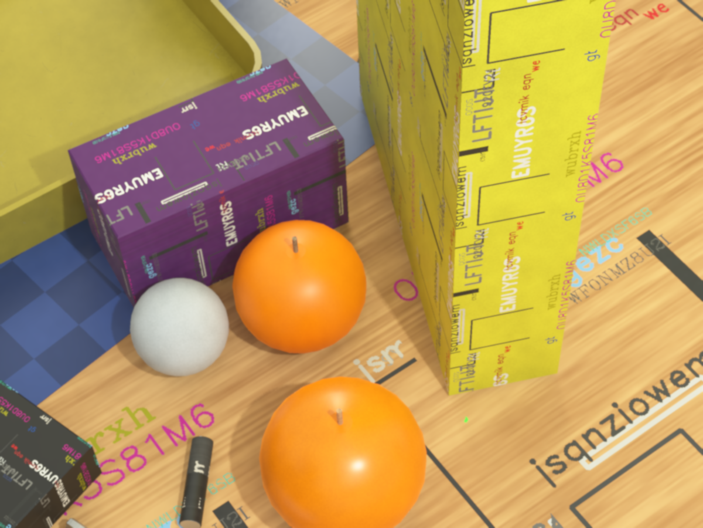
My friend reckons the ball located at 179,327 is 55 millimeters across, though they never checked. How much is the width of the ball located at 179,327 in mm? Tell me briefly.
Approximately 47 millimeters.
